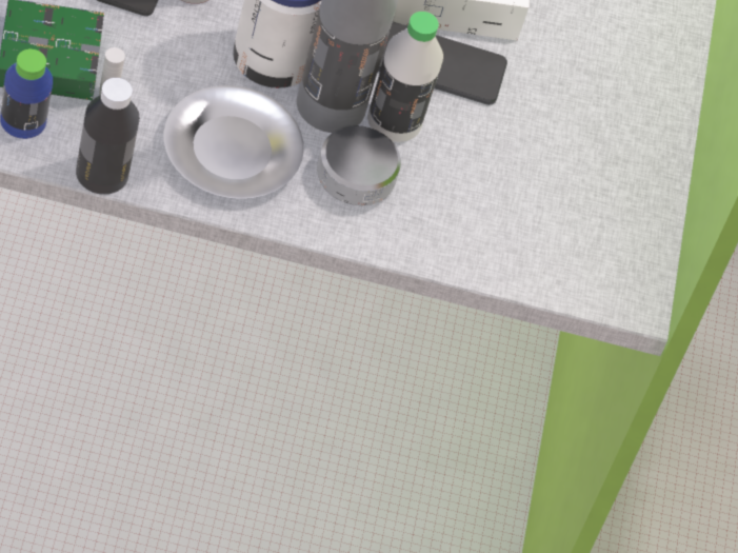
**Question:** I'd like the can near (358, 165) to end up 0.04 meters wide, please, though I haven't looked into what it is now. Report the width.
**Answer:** My estimate is 0.08 meters.

